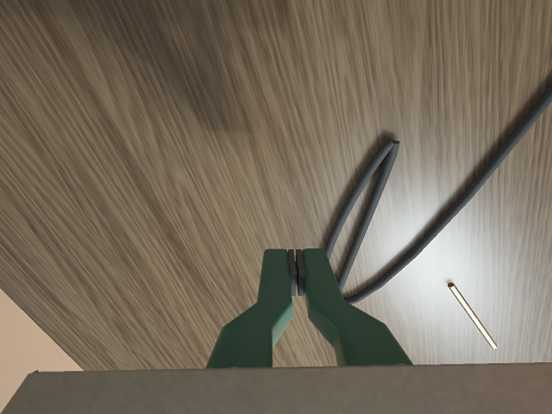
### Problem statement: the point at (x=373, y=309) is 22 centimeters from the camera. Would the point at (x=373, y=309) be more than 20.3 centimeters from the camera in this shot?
Yes.

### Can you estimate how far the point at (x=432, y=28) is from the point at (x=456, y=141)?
Approximately 5.5 centimeters.

